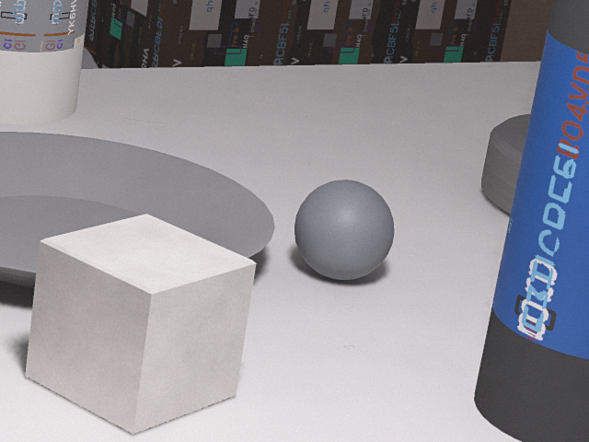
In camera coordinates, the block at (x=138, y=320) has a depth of 24.2 in.
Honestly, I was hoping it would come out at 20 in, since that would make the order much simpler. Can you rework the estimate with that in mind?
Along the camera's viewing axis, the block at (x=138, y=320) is 24.2 in out.
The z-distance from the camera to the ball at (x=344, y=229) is 30.5 in.
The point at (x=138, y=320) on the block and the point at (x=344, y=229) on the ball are 7.1 in apart.
